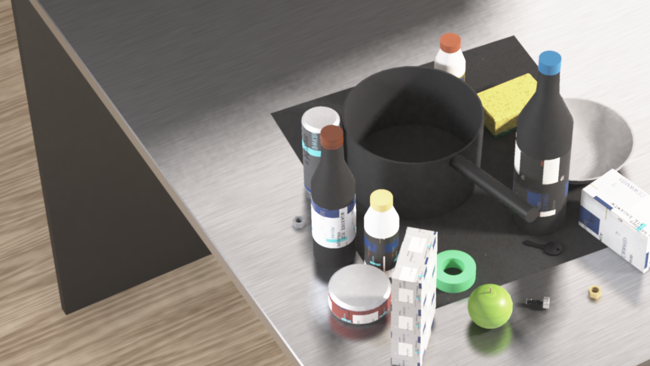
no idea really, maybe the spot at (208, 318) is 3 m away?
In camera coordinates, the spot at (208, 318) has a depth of 3.96 m.
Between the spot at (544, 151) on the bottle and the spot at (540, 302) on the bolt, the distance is 0.2 m.
